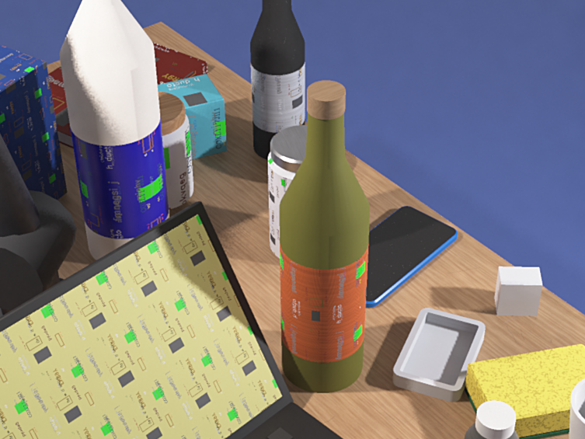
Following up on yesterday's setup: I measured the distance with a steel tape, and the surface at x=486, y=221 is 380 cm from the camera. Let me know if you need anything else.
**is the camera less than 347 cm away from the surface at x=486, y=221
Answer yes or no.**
No

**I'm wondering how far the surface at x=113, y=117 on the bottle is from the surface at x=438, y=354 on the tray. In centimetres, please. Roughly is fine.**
53 cm

